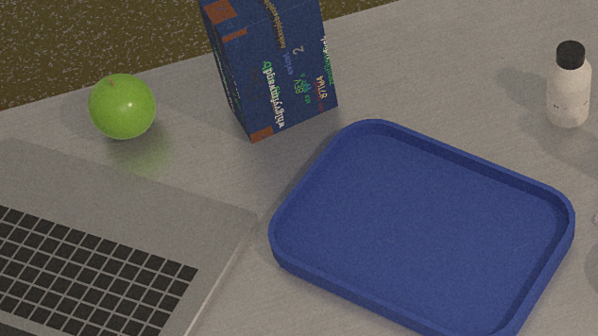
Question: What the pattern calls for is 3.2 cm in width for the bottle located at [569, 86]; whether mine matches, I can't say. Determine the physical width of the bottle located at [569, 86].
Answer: 4.6 cm

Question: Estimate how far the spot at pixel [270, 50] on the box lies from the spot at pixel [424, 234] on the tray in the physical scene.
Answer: 24.5 cm

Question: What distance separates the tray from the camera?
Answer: 120.6 cm

